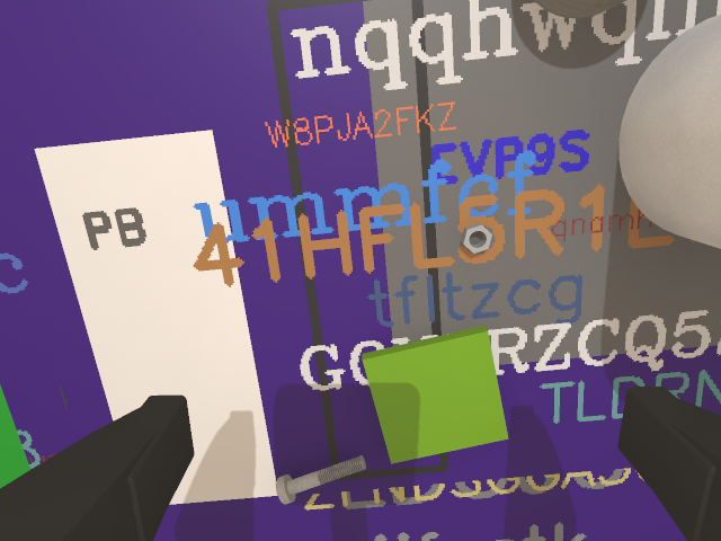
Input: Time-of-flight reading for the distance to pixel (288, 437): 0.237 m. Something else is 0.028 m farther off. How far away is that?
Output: That would be 0.265 m.
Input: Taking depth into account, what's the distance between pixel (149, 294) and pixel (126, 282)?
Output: I get 0.011 m.
